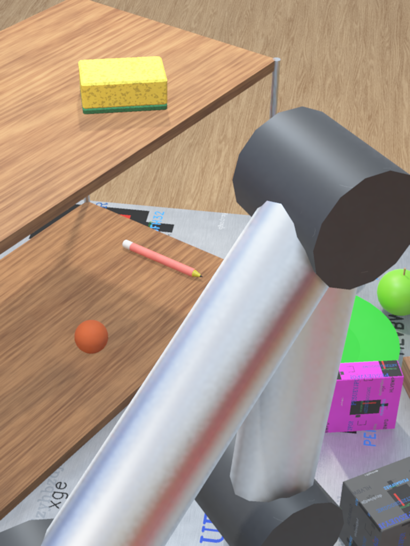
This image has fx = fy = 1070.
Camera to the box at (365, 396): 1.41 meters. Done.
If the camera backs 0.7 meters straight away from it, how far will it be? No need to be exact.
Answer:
2.11 meters.
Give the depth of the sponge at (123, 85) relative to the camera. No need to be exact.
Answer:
Approximately 1.32 meters.
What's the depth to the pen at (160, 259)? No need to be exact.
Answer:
Approximately 1.71 meters.
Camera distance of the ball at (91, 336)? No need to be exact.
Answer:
Approximately 1.51 meters.
